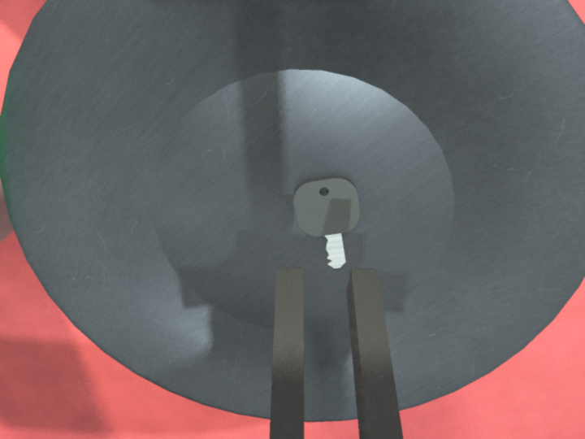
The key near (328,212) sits 0.17 m from the camera.
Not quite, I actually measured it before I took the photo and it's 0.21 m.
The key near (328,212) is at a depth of 0.21 m.
